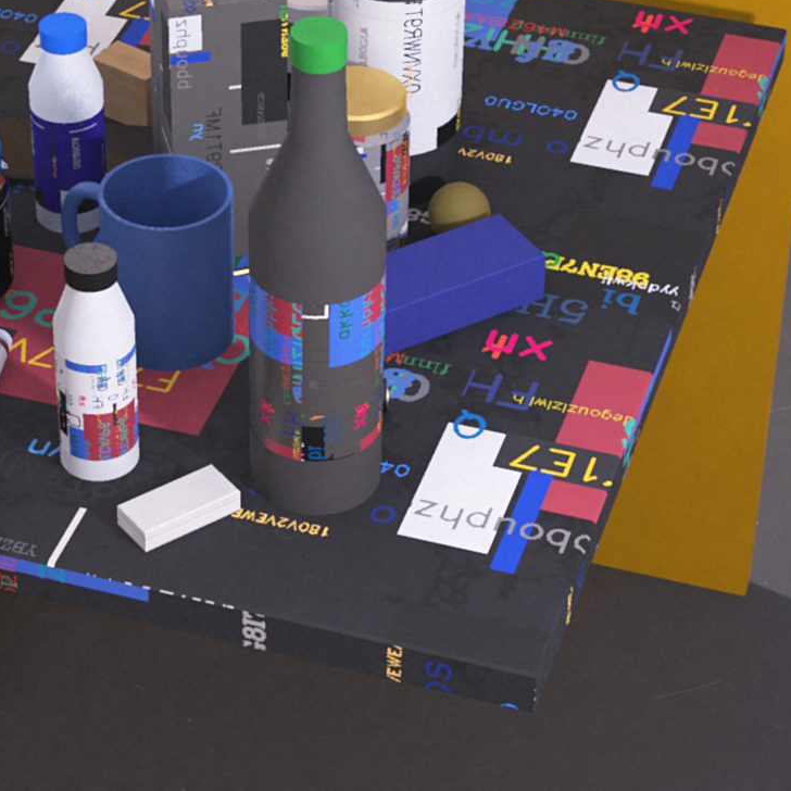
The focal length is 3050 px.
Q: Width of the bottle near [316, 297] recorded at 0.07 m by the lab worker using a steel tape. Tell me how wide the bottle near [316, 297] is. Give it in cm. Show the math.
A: True size = 7.0 cm, as given
Answer: 7.0 cm
